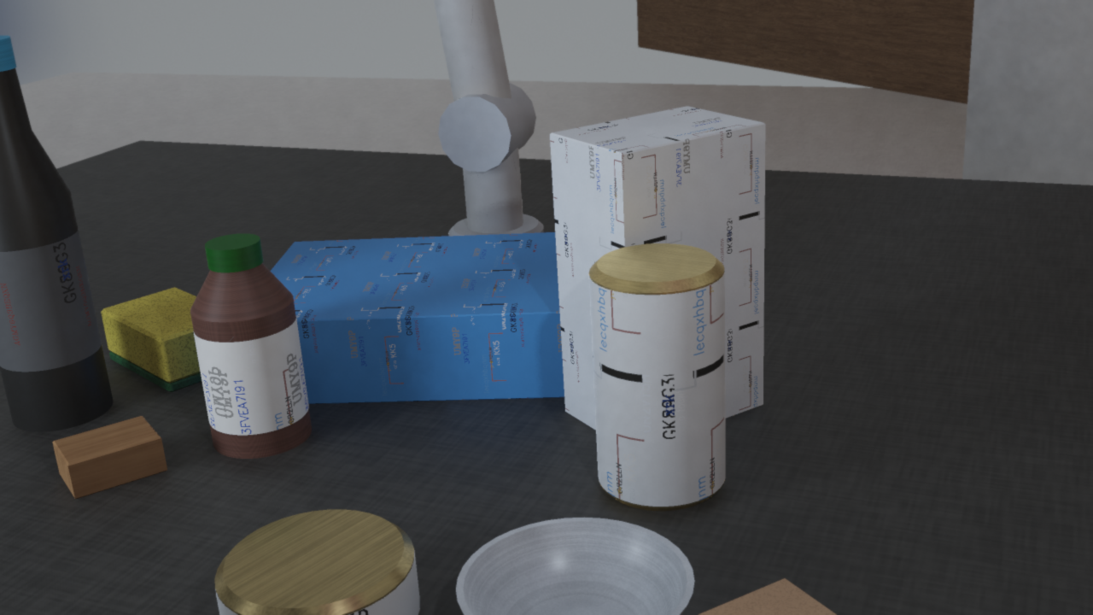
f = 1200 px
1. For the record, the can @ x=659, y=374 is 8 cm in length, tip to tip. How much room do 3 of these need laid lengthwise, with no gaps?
24 cm
